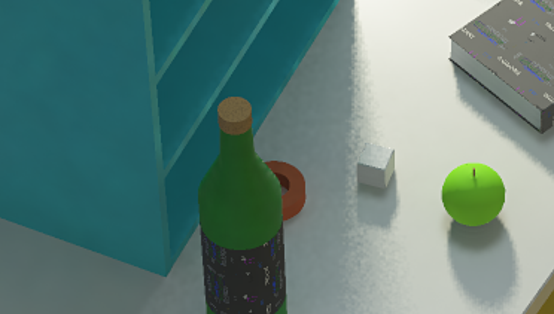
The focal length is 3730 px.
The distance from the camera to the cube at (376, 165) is 3.6 metres.
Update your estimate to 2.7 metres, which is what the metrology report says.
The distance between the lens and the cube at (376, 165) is 2.7 metres.
